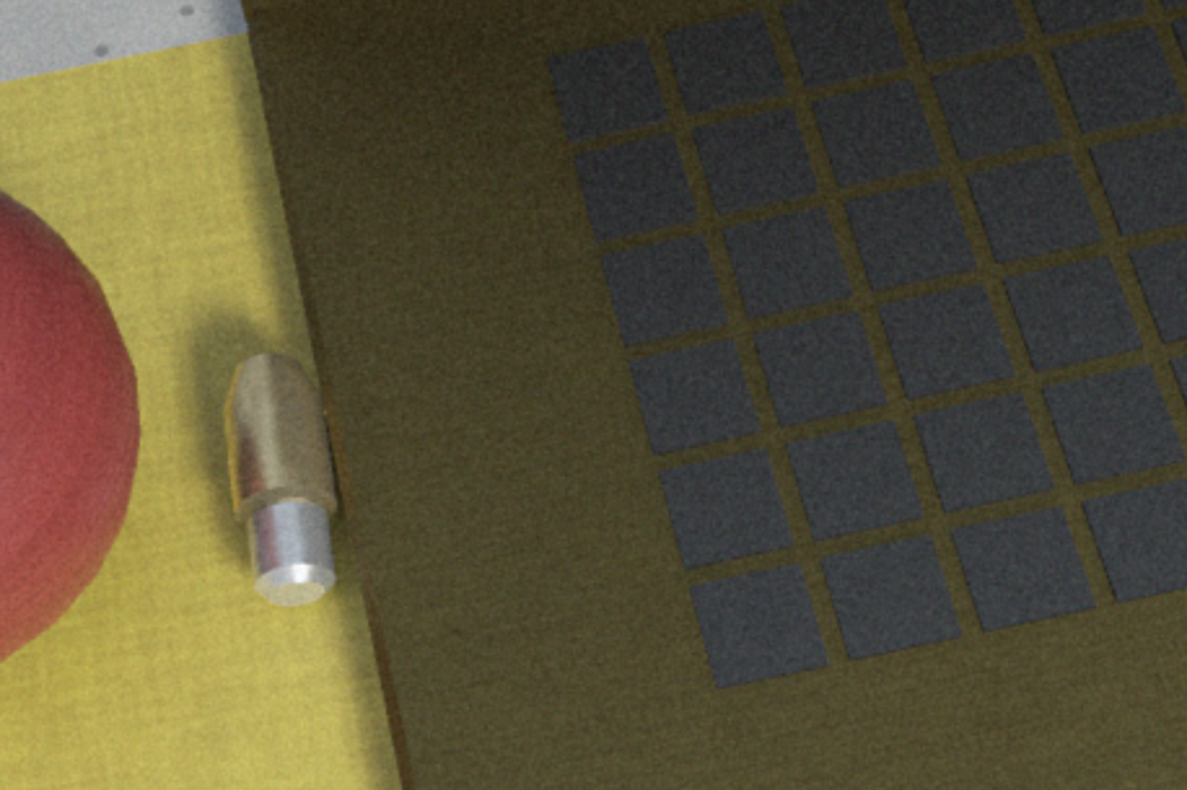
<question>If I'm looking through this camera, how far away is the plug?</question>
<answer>34.1 centimeters</answer>
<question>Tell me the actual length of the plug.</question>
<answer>3.9 centimeters</answer>
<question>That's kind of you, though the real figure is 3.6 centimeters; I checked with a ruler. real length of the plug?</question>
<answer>3.6 centimeters</answer>
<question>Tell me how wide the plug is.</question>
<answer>1.4 centimeters</answer>
